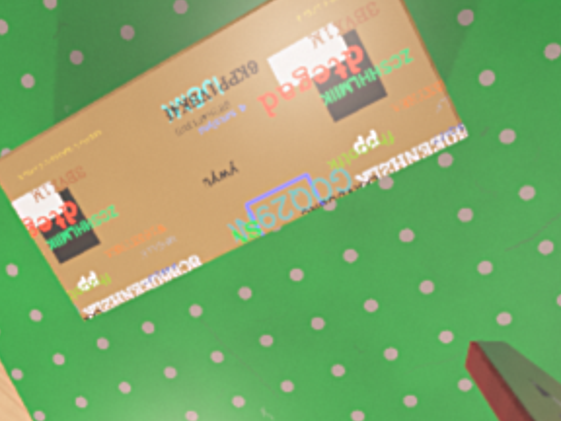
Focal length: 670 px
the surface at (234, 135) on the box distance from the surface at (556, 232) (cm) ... 10.2
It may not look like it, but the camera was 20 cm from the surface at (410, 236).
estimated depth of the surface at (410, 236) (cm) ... 20
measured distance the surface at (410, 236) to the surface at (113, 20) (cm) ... 10.5
